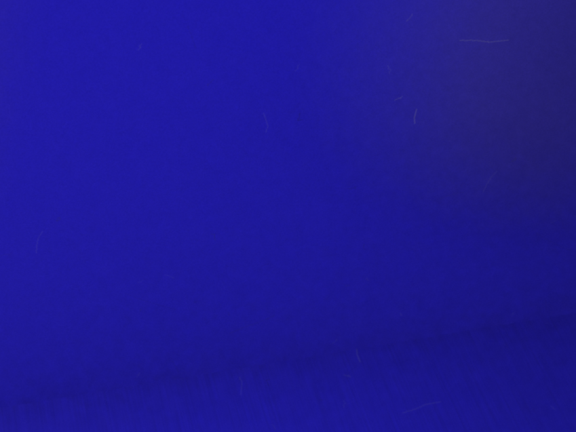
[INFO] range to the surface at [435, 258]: 9.6 inches
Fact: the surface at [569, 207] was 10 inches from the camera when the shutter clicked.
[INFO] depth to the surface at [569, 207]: 10 inches
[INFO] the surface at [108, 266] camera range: 8.8 inches
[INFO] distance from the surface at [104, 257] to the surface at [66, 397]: 2 inches
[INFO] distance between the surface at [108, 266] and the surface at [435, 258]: 3.2 inches
